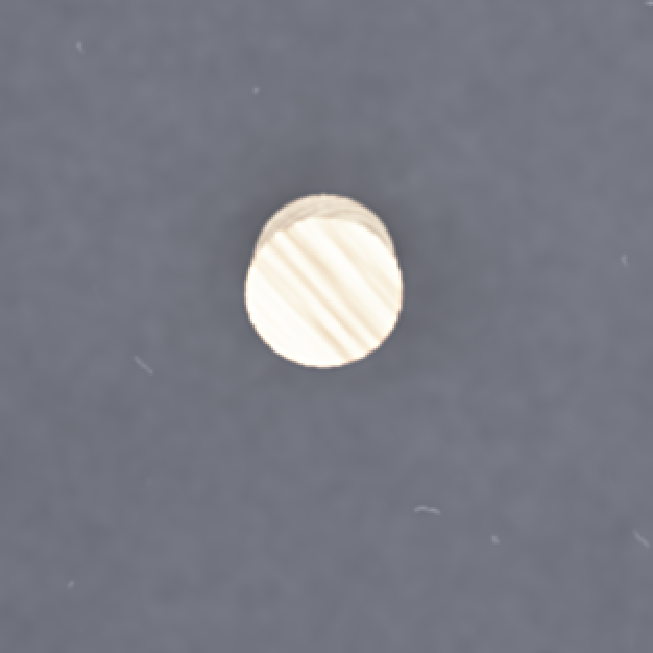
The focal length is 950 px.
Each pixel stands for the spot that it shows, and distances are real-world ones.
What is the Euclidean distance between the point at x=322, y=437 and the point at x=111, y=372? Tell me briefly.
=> approx 63 mm
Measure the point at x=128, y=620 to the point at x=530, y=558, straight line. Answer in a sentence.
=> I'd say 124 mm.
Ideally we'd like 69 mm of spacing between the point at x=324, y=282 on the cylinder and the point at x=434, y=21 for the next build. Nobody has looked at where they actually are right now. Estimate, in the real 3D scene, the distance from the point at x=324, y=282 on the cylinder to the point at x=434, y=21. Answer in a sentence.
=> I get 75 mm.
